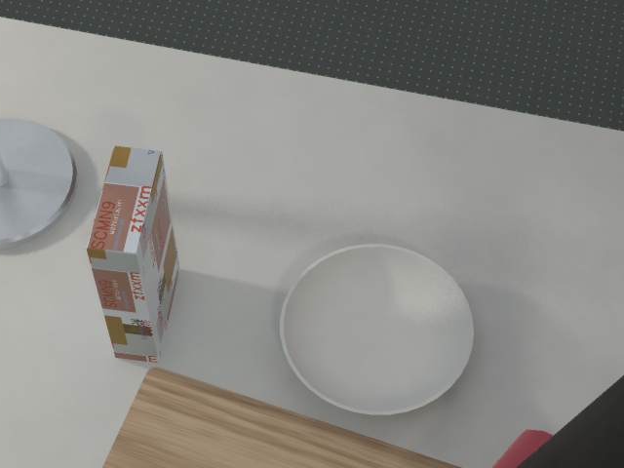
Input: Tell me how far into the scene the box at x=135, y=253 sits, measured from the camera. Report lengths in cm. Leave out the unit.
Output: 92
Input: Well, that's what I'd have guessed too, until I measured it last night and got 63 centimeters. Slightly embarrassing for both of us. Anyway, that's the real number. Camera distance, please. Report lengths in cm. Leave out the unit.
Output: 63
